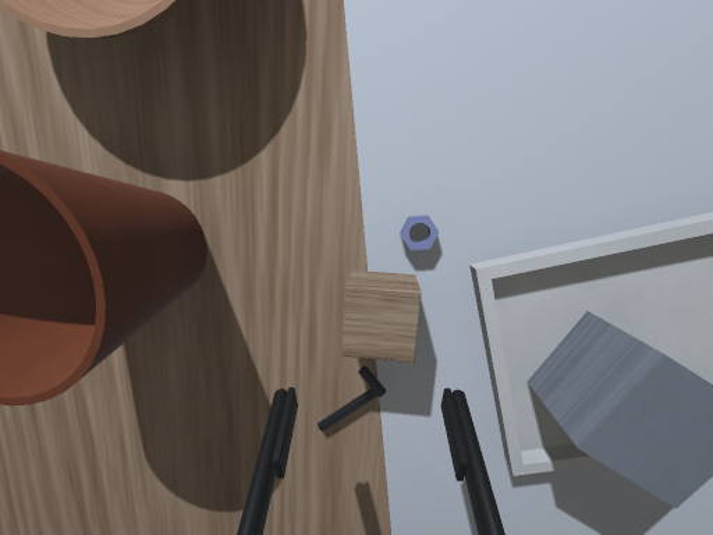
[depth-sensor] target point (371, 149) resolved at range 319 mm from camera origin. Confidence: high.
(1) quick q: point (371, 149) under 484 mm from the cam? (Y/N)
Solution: Y
